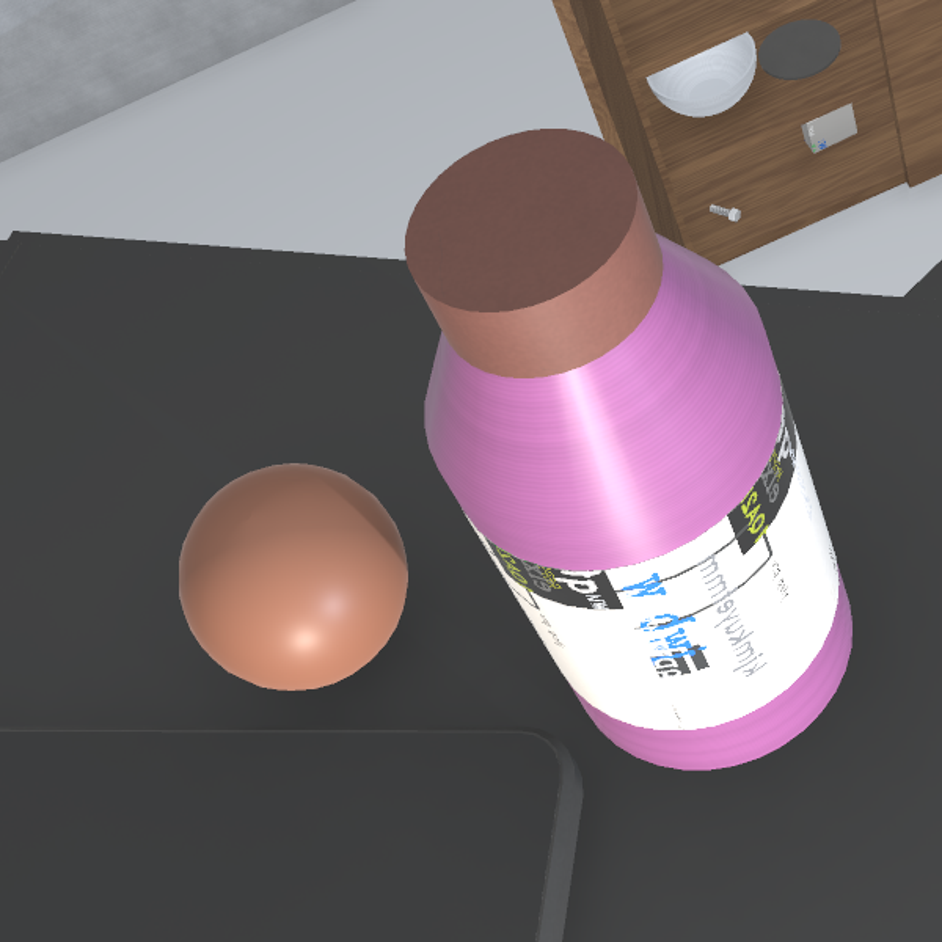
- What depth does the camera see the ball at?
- 28.2 cm
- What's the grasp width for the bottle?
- 4.7 cm
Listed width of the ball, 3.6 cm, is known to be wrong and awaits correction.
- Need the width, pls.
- 3.8 cm
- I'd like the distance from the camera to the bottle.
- 21.8 cm
